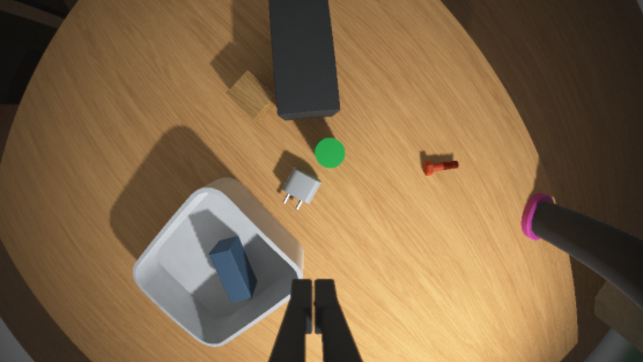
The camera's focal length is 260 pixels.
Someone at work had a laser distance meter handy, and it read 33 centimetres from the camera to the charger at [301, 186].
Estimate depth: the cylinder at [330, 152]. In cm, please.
30.1 centimetres
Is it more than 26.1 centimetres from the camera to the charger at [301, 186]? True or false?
True
